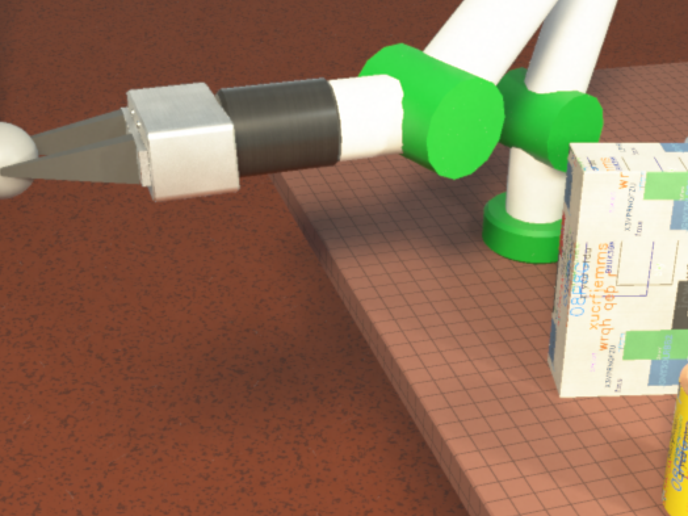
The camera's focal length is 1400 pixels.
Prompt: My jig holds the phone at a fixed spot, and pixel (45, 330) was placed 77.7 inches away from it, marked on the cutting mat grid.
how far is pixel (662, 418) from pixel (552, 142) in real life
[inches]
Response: 8.3 inches

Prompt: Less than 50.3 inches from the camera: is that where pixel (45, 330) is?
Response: no

